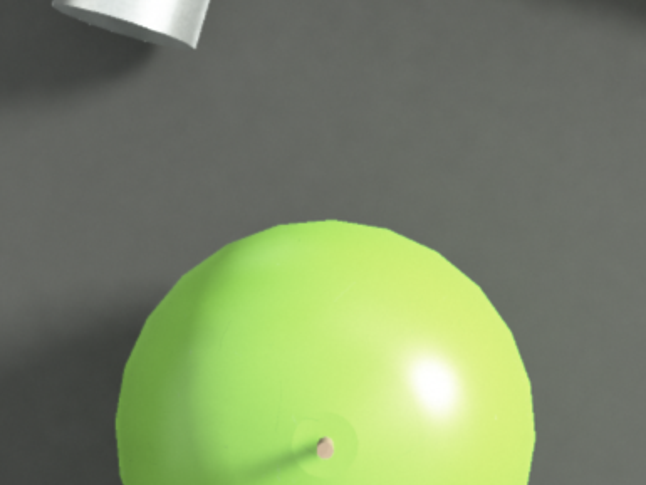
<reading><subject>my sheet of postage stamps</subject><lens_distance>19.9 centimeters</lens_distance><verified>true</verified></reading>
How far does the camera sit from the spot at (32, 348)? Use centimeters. I'd say 34.4 centimeters.
